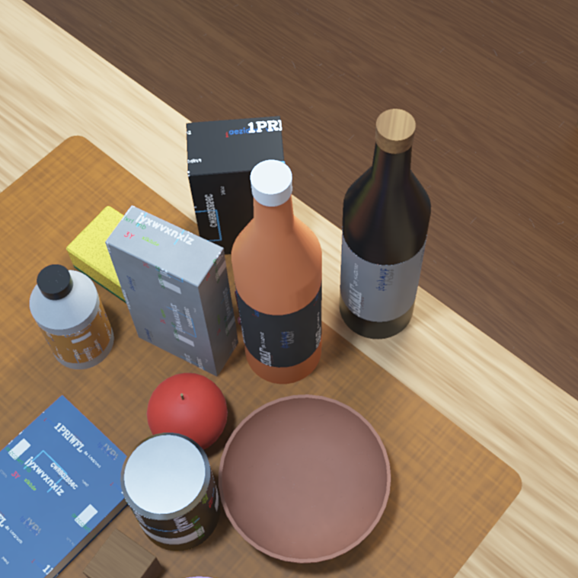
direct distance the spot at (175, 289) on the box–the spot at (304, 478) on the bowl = 8.7 inches
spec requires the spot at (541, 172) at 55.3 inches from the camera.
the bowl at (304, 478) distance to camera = 37.1 inches
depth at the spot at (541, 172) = 80.1 inches
